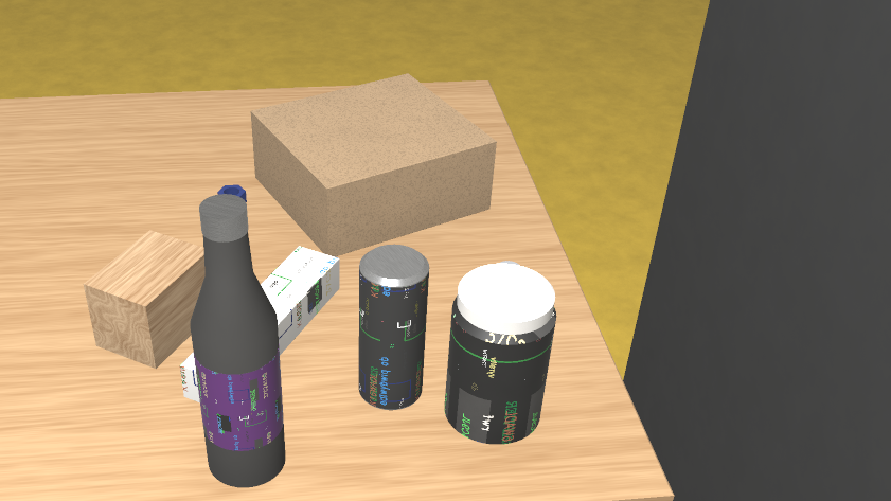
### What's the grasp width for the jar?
about 74 millimetres

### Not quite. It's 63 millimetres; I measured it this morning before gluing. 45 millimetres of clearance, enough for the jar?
no

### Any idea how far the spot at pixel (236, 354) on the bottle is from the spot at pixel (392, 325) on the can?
about 119 millimetres

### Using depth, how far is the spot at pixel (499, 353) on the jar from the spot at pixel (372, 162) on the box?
about 269 millimetres

